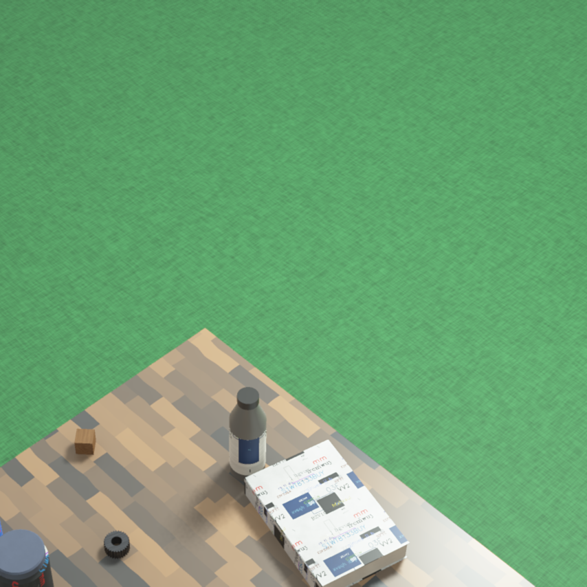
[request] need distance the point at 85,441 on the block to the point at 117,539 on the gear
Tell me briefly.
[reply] 0.17m or so.
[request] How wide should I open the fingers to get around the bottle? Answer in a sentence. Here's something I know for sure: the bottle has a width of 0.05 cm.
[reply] Roughly 0.05m. The 0.05 cm figure must have the wrong number or unit.
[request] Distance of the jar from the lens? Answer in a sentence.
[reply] That's 1.72m.
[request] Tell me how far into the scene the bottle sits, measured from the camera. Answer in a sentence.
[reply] It's 1.86m away.
